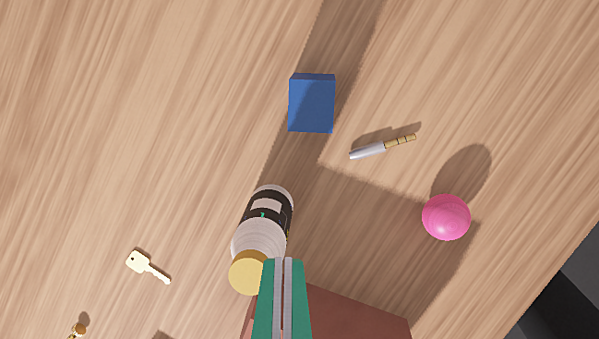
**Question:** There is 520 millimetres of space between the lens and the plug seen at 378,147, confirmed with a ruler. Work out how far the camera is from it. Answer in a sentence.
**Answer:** The camera is 520 millimetres from the plug seen at 378,147.

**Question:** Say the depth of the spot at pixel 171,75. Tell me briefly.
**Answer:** Depth: 522 millimetres.

